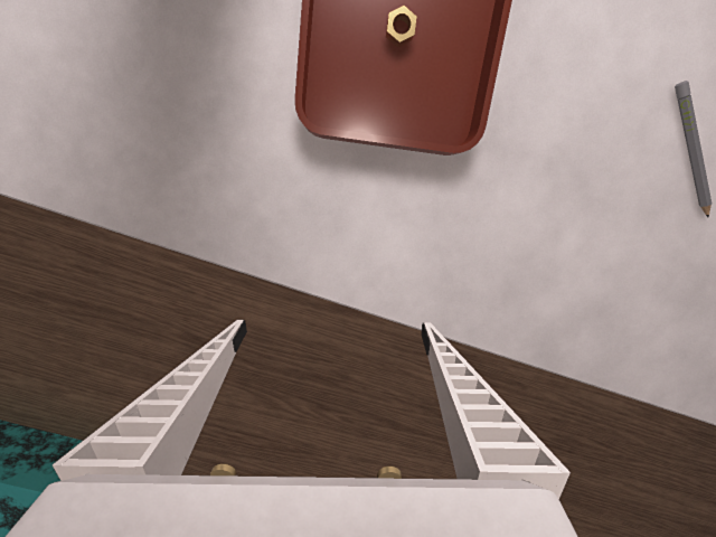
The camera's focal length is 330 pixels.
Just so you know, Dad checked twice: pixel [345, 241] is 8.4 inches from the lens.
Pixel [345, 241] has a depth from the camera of 8.4 inches.
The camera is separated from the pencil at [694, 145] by 7.9 inches.
